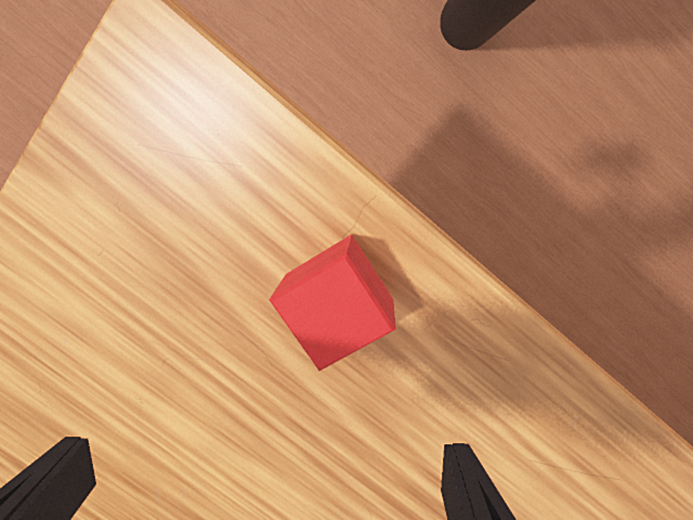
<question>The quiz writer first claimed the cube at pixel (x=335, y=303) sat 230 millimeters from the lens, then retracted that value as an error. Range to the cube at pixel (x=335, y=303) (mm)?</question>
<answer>171 millimeters</answer>
